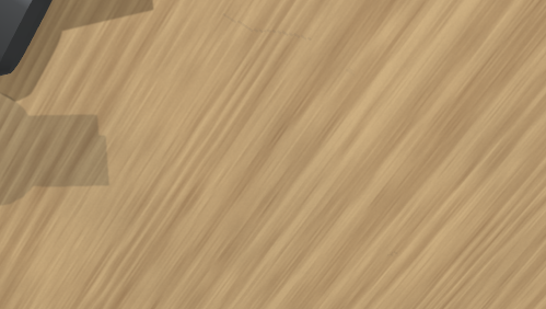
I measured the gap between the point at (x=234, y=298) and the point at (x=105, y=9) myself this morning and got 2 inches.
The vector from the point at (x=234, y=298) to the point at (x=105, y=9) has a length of 2 inches.
